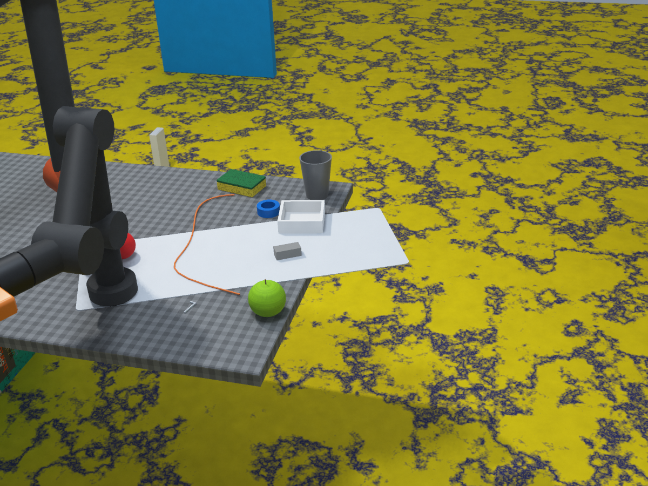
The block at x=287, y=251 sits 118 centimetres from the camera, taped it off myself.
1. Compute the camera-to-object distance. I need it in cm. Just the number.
118
